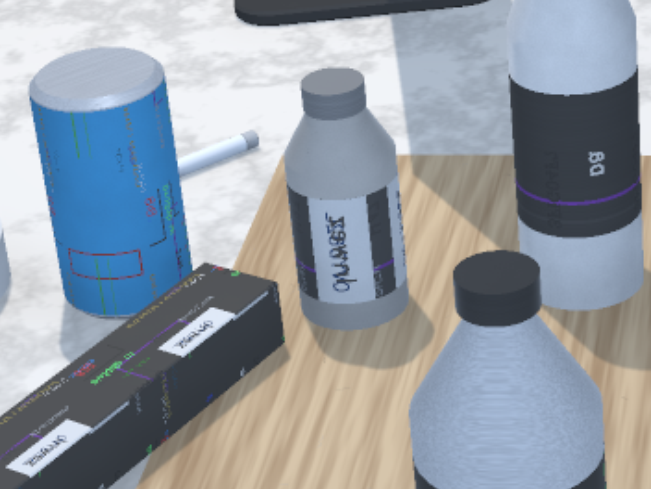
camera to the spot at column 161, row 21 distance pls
1.475 meters

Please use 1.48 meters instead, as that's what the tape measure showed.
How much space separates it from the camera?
1.48 meters

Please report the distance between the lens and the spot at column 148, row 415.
1.039 meters

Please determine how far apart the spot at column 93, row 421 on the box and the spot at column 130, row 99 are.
0.173 meters

